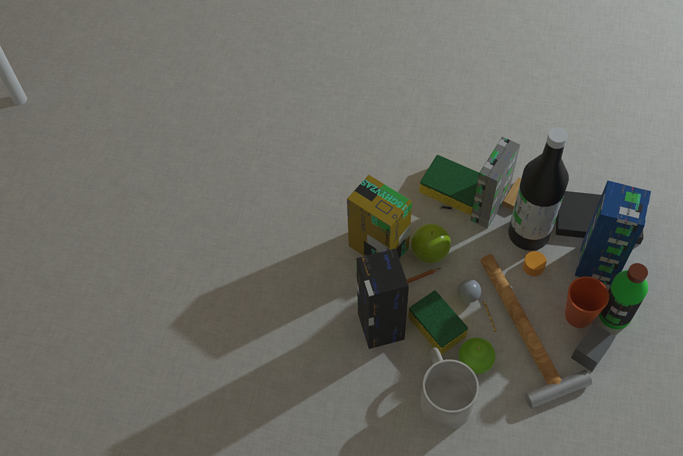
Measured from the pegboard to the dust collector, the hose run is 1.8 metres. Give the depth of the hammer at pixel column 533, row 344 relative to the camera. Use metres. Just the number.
1.5
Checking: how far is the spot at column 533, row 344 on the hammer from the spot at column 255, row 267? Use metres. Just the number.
0.5
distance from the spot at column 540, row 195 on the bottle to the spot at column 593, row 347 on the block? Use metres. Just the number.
0.3
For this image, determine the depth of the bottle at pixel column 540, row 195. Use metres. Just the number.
1.5
